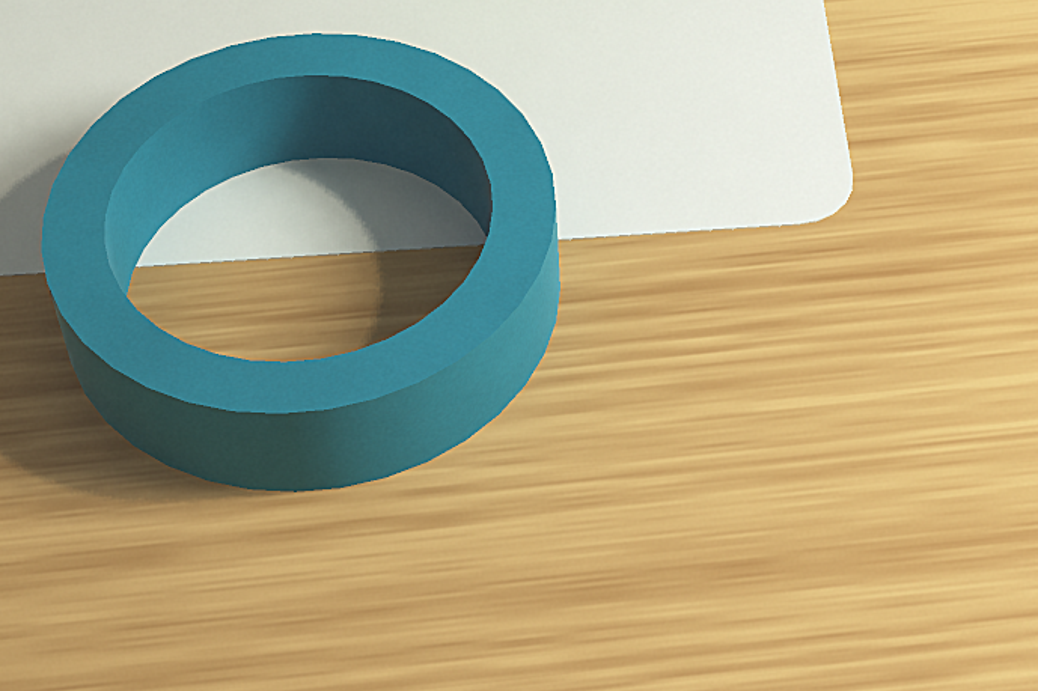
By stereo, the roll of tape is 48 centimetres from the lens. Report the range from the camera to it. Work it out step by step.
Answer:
Depth ~ 48.0 cm, as given
No estimate is needed, so the answer is 48.0 cm.
